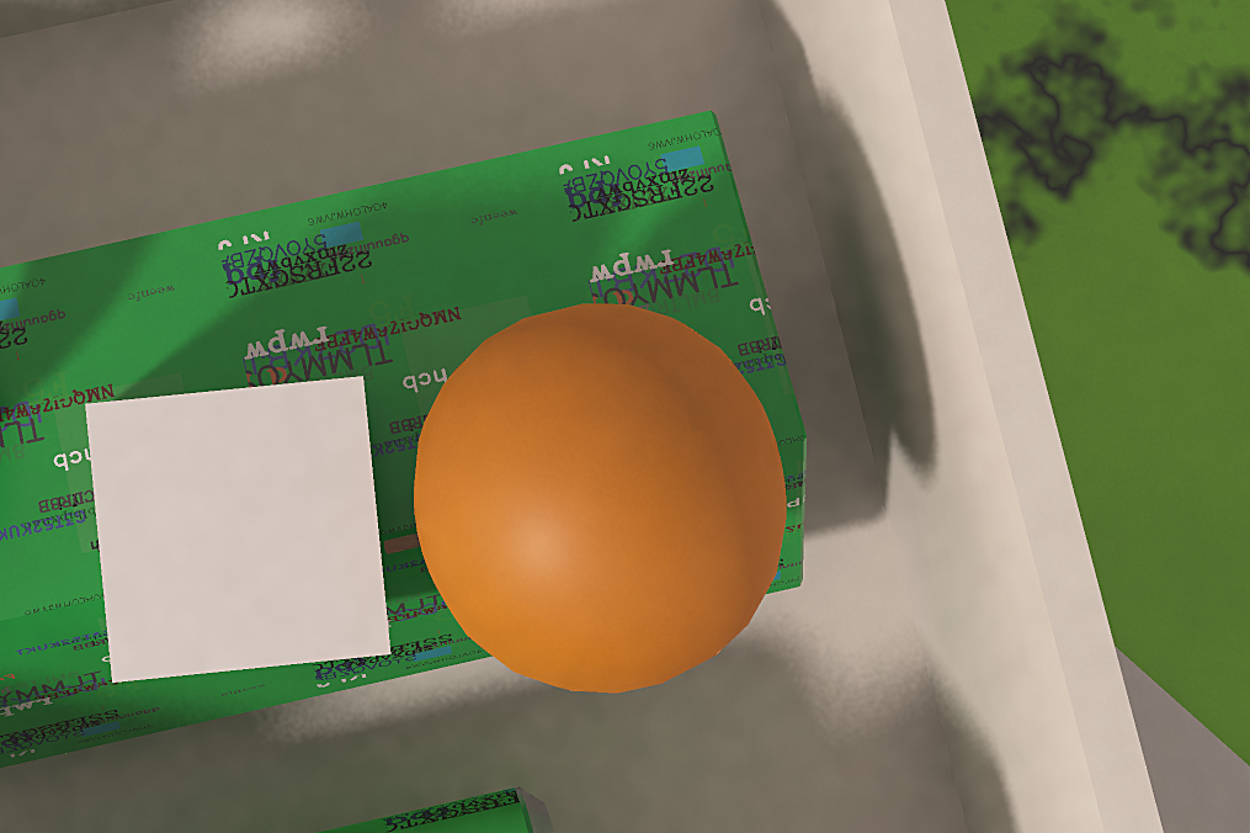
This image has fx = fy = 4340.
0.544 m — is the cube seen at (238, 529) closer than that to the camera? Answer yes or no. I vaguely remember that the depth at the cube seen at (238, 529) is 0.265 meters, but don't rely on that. no
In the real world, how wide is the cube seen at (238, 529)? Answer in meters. 0.049 m, roughly.
